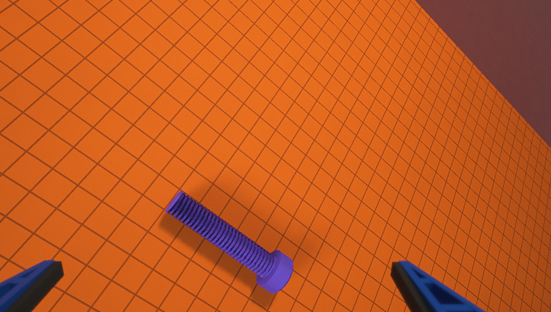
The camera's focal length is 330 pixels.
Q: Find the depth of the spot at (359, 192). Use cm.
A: 35 cm
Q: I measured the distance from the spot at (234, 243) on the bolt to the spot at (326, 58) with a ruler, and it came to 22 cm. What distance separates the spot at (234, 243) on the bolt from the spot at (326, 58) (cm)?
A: 22 cm
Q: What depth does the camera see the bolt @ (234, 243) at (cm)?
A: 25 cm
